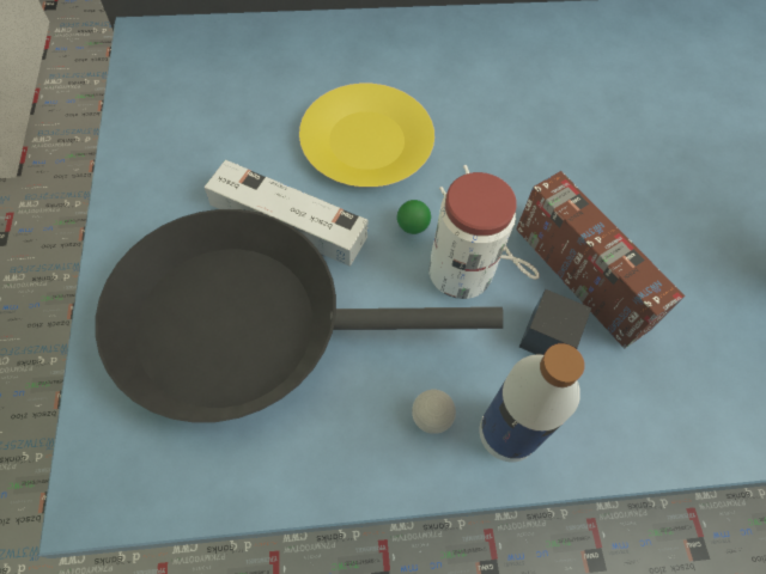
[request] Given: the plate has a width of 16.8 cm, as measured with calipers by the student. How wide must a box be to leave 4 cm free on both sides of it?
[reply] 24.8 cm.
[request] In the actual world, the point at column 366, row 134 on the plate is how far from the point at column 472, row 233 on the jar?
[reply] Around 28.1 cm.
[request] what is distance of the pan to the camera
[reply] Around 67.7 cm.
